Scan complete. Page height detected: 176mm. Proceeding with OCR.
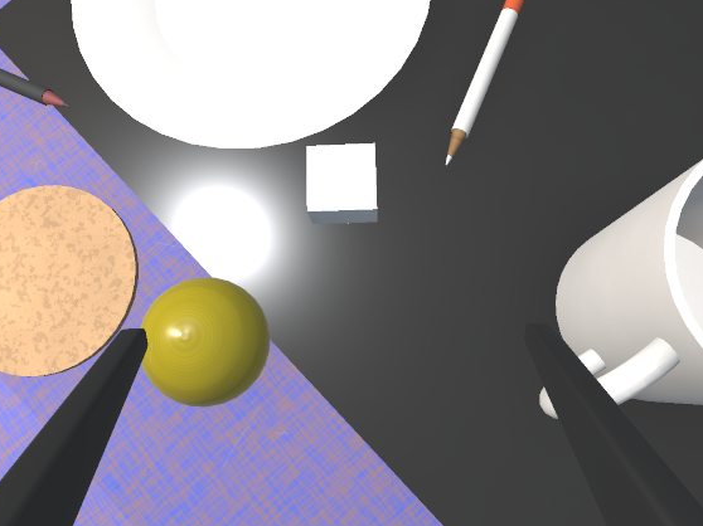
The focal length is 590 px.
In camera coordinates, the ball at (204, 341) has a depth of 233mm.
